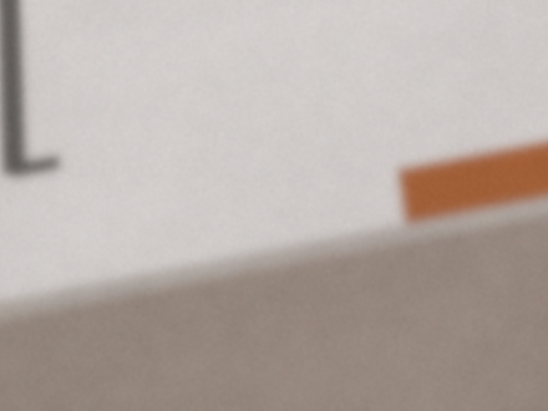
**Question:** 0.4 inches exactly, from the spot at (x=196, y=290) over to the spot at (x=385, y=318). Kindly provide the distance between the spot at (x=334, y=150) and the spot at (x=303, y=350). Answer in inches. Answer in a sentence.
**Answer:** From the spot at (x=334, y=150) to the spot at (x=303, y=350) it is 0.4 inches.

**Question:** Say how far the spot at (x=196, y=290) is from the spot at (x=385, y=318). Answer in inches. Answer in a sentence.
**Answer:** Taking depth into account, the spot at (x=196, y=290) and the spot at (x=385, y=318) are 0.4 inches apart.

